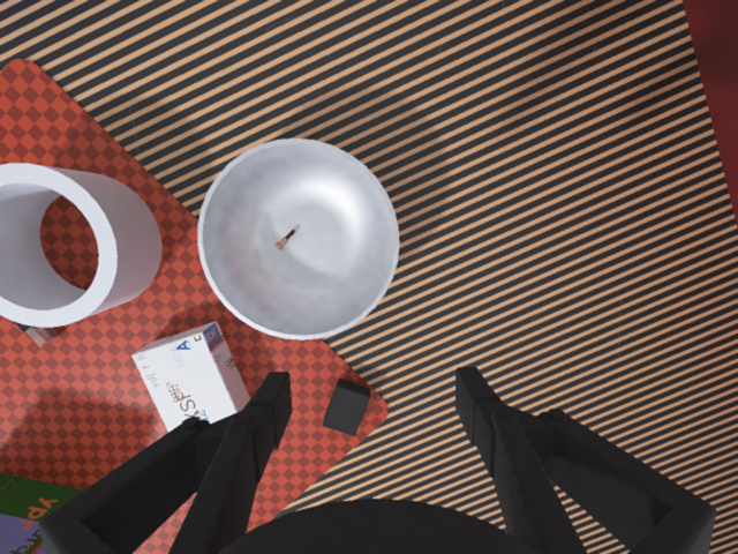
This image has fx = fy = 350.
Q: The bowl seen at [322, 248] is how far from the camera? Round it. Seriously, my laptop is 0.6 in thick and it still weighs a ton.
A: Roughly 10 in from the viewpoint.
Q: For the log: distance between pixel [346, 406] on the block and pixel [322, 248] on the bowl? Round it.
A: It's about 5 in.
